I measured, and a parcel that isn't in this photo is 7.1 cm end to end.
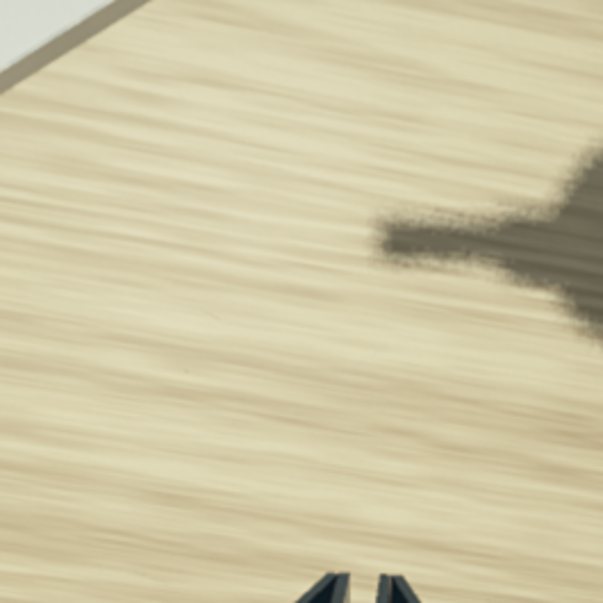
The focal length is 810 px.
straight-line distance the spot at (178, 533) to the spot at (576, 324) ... 15 cm.
